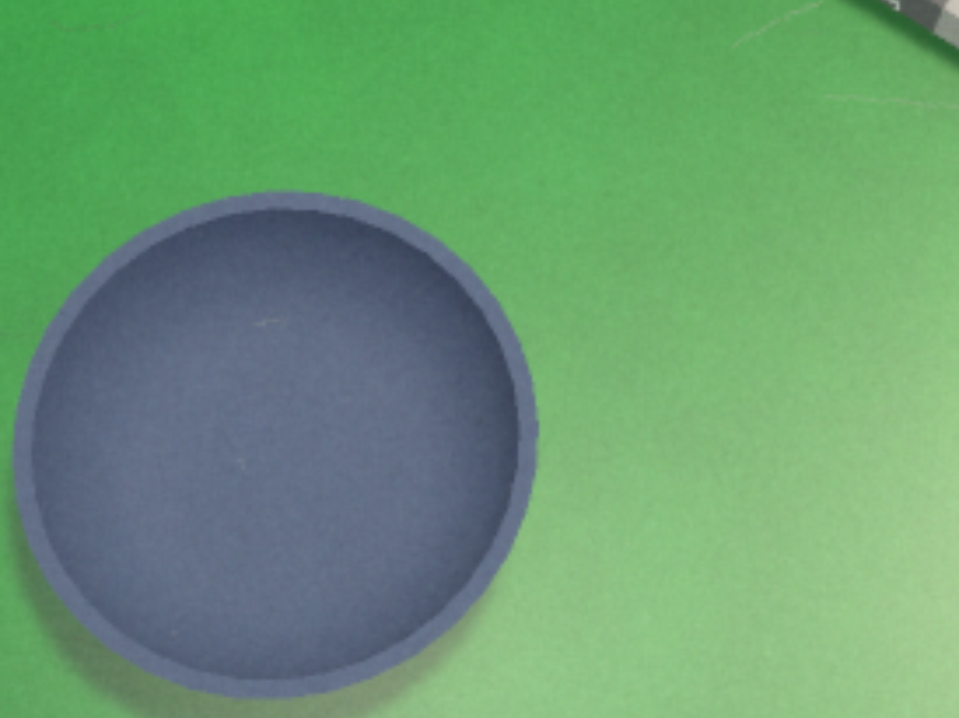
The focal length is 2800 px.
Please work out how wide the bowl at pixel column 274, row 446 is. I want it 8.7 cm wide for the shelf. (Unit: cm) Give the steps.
Depth ≈ 43.9 cm
Edge pixels: (15, 446), (537, 446)
Size in pixels = 537 - 15 = 522 px
Actual size = depth * size in pixels / focal length = 43.9 * 522 / 2800 = 8.2 cm
